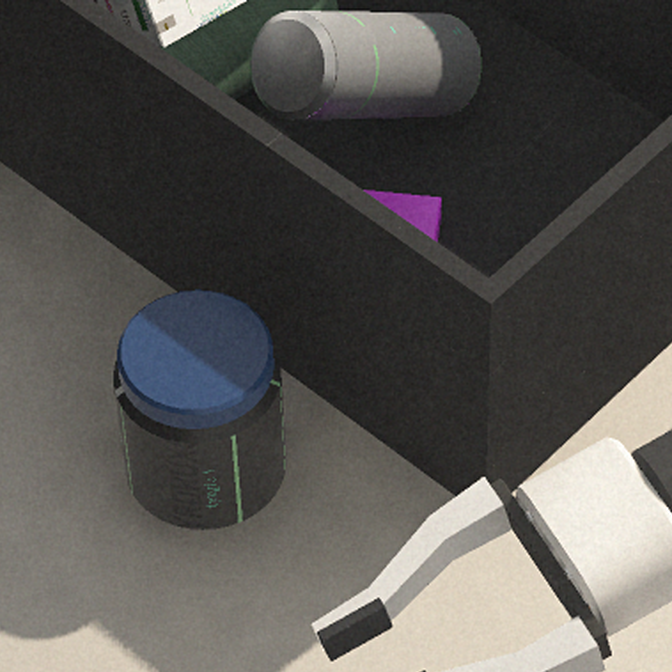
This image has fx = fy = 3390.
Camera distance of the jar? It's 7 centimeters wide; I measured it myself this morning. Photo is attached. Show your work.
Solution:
Physical span ≈ 7.0 cm (given)
Endpoints: (117, 415), (282, 405)
Span in pixels = sqrt((282 - 117)^2 + (415 - 405)^2) = 165 px
Depth = focal length * physical span / span in pixels = 3390 * 7.0 / 165 = 143.8 cm
